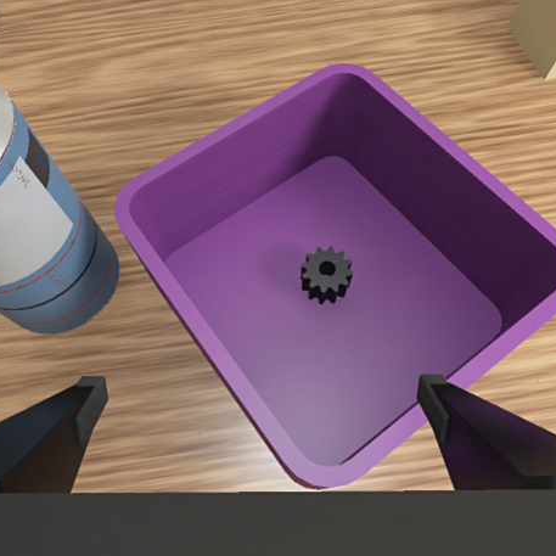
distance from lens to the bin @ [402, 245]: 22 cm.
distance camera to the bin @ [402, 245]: 22 cm
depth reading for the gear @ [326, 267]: 21 cm
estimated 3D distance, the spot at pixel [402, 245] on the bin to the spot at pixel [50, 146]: 19 cm
